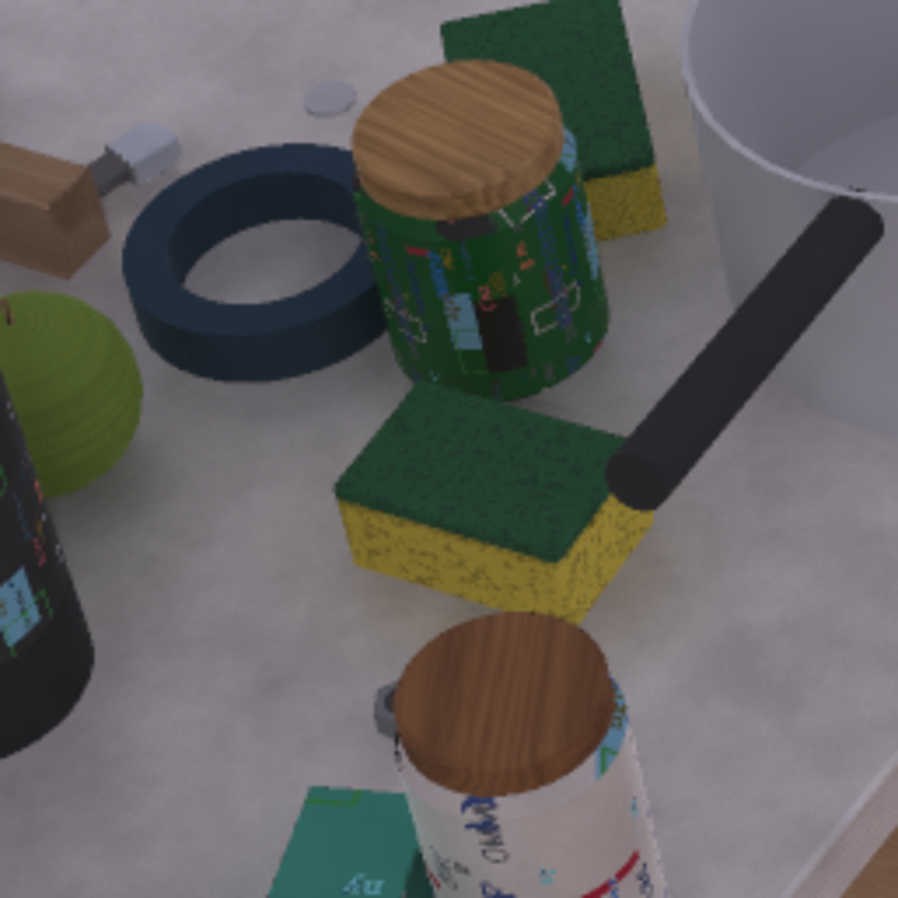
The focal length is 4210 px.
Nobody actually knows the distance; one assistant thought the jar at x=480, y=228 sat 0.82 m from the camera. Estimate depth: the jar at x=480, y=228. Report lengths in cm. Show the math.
Physical size ≈ 8.0 cm
Edges: (370, 255), (589, 208)
Apparent size = √((589 - 370)² + (255 - 208)²) = 224 px
Depth = focal length × physical size / apparent size = 4210 × 8.0 / 224 = 150.4 cm
